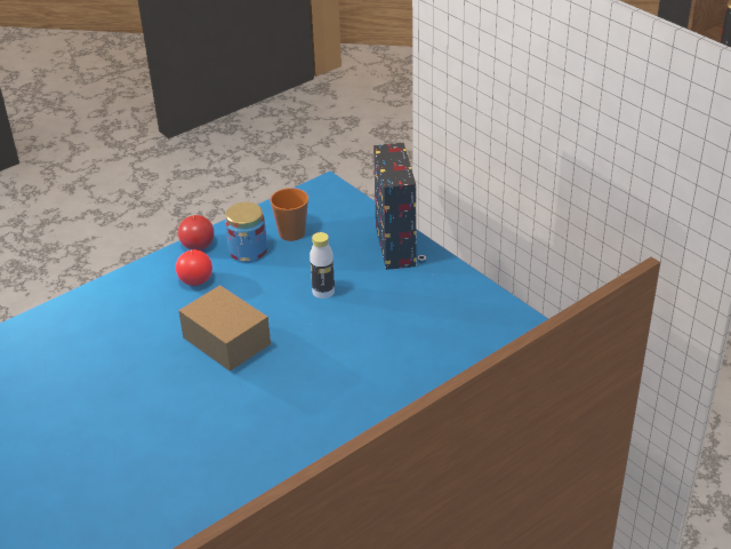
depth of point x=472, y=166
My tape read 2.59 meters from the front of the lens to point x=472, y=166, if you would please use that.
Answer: The camera is 2.59 meters from point x=472, y=166.
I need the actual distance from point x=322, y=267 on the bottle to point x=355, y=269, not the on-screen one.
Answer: Straight line: 0.13 meters.
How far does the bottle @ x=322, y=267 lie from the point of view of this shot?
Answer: Depth: 2.18 meters.
